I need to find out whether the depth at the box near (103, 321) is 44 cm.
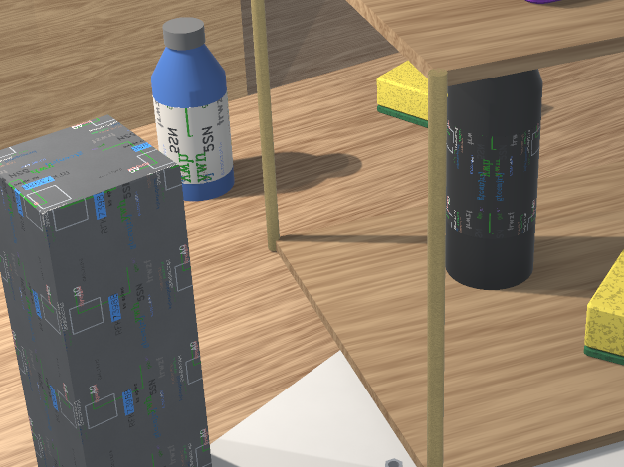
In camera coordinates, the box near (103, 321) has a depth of 68 cm.
